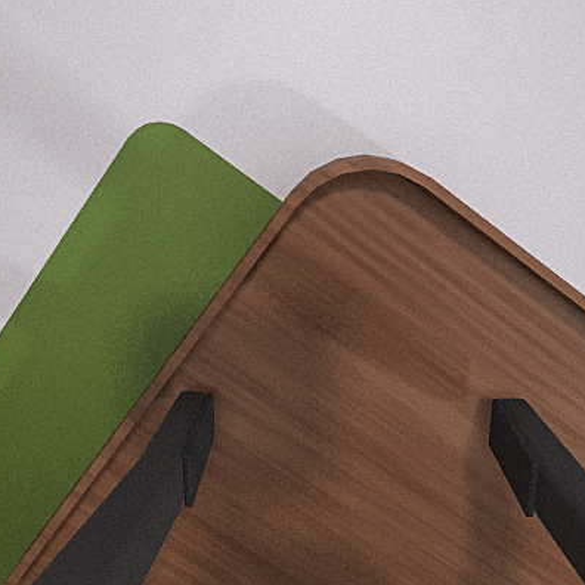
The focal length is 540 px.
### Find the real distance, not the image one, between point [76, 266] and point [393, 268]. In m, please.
0.082m

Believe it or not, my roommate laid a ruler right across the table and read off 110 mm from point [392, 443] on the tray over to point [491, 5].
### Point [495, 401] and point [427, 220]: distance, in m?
0.046m

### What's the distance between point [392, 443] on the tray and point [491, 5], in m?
0.11m

